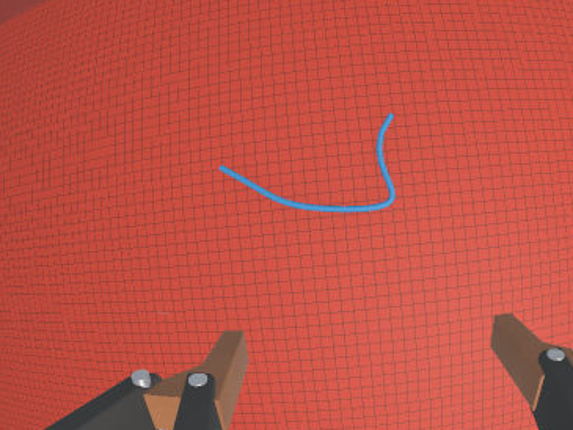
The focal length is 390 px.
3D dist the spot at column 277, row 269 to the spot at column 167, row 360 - 13 cm.
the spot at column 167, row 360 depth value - 32 cm.
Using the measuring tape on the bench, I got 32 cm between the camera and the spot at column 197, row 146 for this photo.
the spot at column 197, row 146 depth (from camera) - 32 cm.
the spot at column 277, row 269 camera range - 31 cm.
